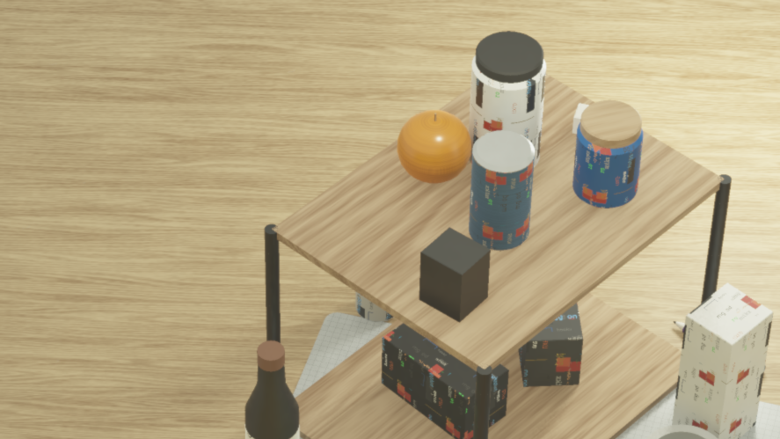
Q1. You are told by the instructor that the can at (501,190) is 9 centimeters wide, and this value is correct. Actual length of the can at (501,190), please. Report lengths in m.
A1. Around 0.19 m

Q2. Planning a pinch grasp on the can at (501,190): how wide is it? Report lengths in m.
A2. 0.09 m

